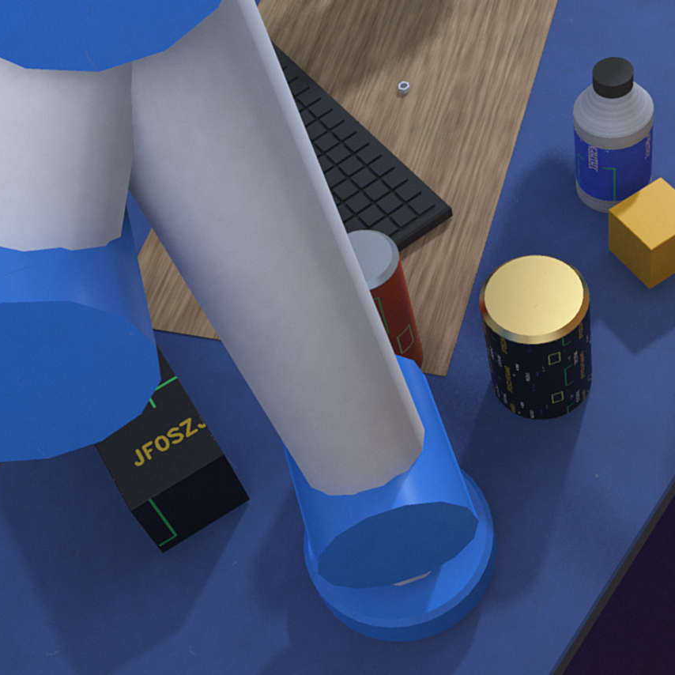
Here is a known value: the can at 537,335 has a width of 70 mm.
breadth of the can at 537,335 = 70 mm
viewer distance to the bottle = 892 mm
